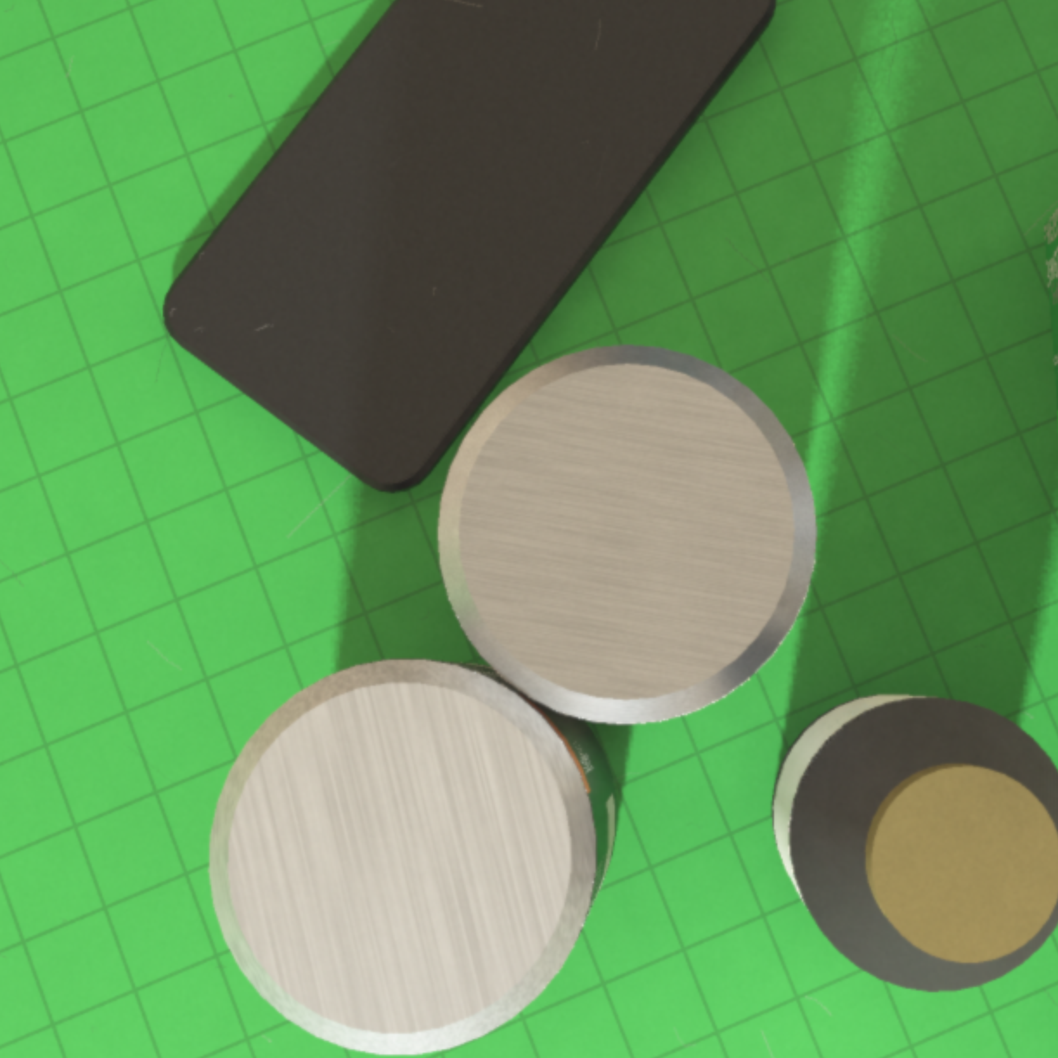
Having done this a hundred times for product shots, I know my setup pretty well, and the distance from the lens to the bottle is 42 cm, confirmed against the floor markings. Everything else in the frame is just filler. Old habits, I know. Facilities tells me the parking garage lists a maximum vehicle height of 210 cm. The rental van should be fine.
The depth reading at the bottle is 42 cm.
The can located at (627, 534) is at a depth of 46.3 cm.
